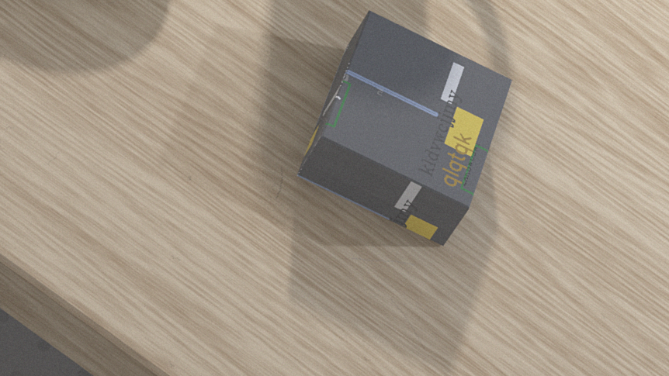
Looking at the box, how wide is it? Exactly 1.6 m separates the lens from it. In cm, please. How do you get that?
Depth ≈ 160.0 cm, as given
Opposite edges: (329, 91), (483, 165)
Span in the image = sqrt((483 - 329)^2 + (165 - 91)^2) = 171 px
Focal length ≈ 3580 px
Real span = depth * span in the image / focal length = 160.0 * 171 / 3580 = 7.6 cm
